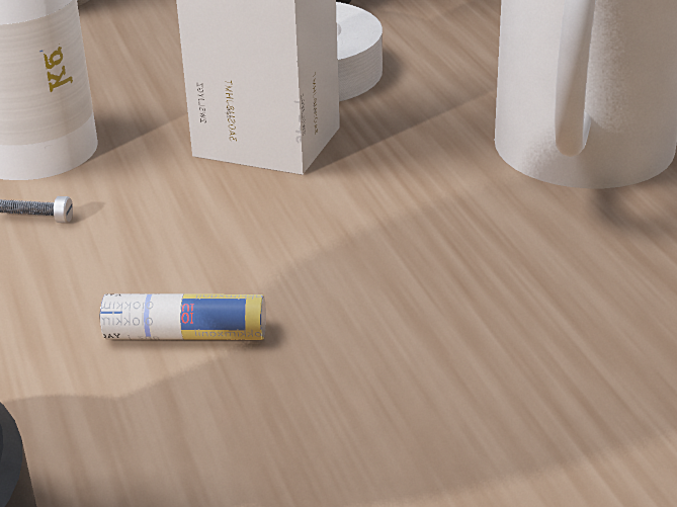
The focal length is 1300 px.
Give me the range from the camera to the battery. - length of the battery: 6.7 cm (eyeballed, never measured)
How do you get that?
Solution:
Physical size ≈ 5.1 cm
Edge pixels: (99, 316), (265, 317)
Size in pixels = √((265 − 99)² + (317 − 316)²) = 166 px
Distance = focal length × physical size / size in pixels = 1300 × 5.1 / 166 = 39.9 cm
